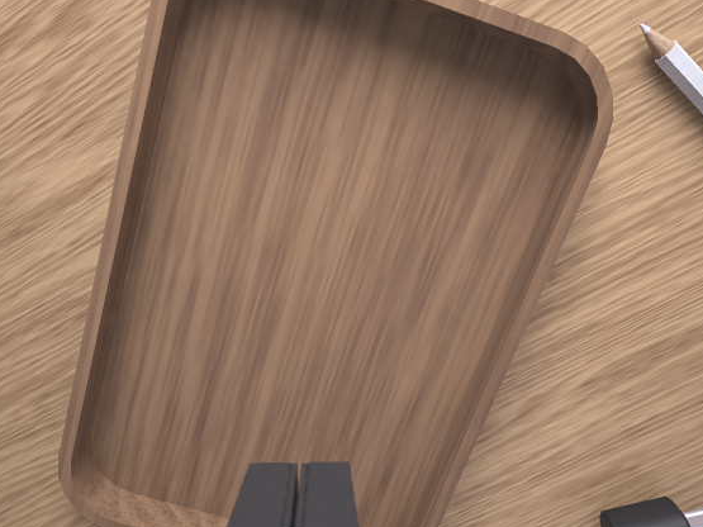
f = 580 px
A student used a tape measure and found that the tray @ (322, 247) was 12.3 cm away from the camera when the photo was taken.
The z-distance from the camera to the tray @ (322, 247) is 12.3 cm.
